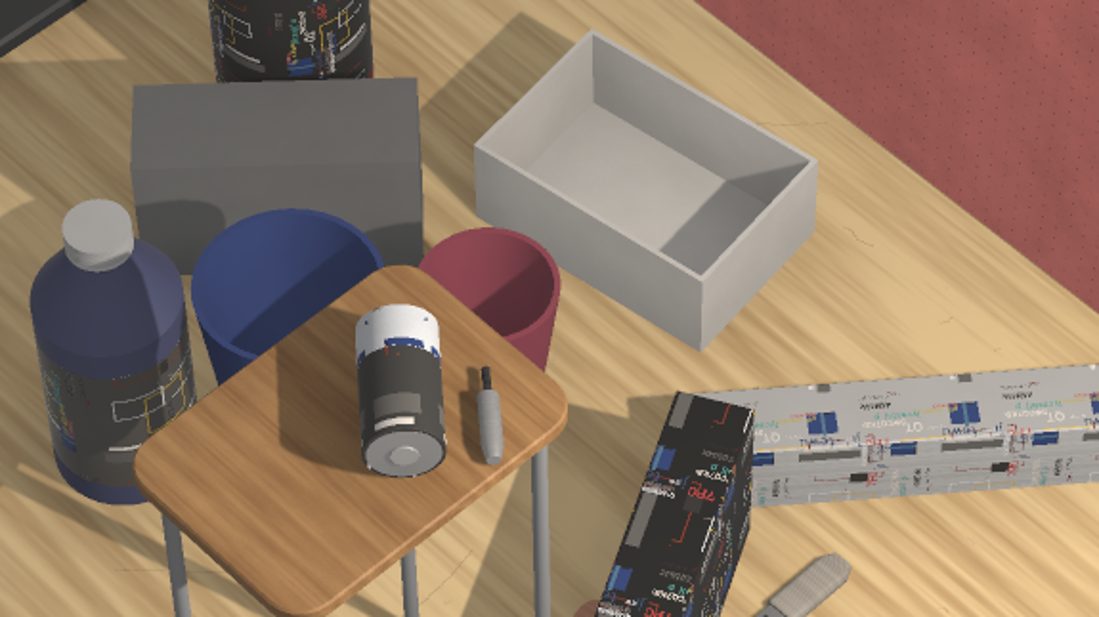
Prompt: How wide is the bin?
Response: Looks like 0.15 meters.

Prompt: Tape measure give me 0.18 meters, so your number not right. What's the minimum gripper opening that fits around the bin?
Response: The answer is 0.18 meters.

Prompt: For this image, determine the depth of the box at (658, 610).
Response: 2.39 meters from the camera.

